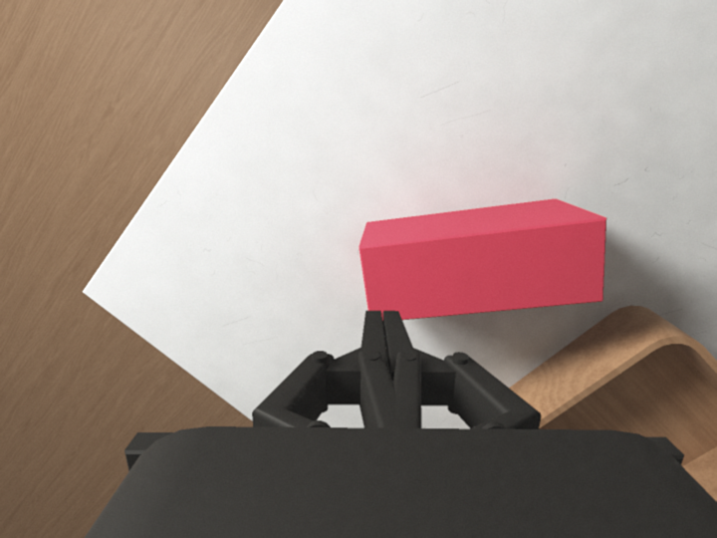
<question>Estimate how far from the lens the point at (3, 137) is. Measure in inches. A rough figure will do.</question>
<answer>I'd say 47 in.</answer>
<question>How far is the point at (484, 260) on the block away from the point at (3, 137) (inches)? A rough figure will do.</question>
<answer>About 60 in apart.</answer>
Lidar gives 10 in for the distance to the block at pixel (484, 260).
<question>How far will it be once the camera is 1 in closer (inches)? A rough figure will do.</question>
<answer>Going by the figure you gave, it's 9 in.</answer>
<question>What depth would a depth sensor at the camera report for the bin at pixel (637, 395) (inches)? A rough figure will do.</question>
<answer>It's 14 in away.</answer>
